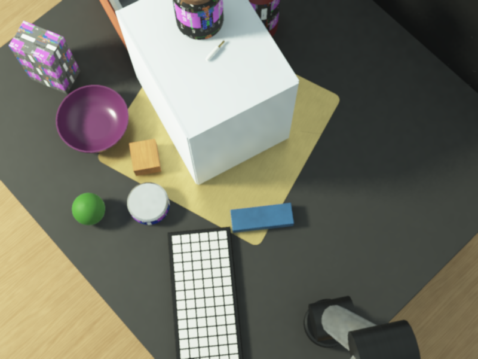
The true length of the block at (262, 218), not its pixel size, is 13 cm.
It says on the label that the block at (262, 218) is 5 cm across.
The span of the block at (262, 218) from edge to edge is 5 cm.
